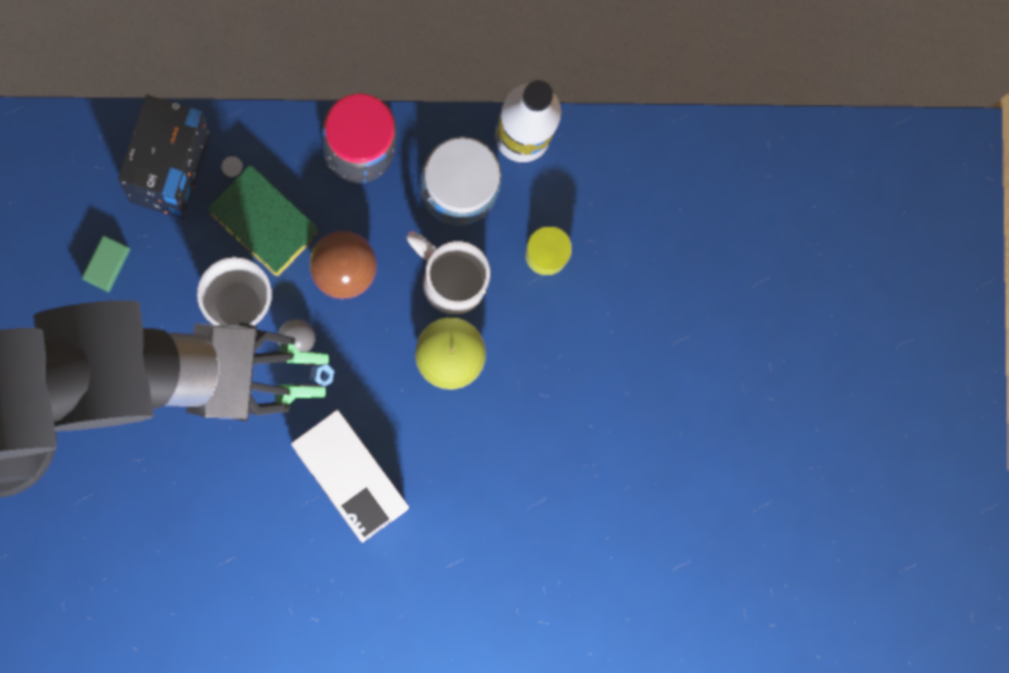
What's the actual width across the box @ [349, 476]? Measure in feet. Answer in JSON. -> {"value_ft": 0.2}
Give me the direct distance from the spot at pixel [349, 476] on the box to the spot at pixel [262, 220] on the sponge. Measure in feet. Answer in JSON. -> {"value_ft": 1}
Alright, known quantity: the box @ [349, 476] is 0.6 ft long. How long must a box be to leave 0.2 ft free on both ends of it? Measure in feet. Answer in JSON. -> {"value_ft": 1}
